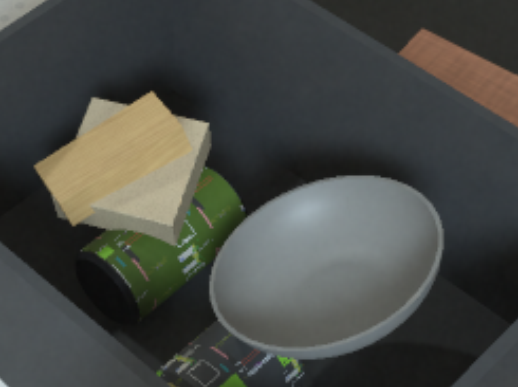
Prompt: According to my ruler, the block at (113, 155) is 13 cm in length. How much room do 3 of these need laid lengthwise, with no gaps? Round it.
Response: It works out to 39 cm.

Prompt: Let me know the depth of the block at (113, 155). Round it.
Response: The block at (113, 155) is at a depth of 109 cm.

